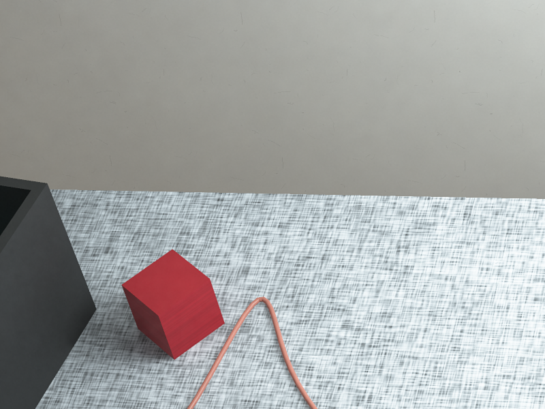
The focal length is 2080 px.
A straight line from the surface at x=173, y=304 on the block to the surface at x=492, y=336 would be 0.21 metres long.
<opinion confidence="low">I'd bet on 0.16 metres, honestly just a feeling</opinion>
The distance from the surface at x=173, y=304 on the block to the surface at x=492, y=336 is 0.21 metres.
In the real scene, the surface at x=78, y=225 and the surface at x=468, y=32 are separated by 0.34 metres, point to point.
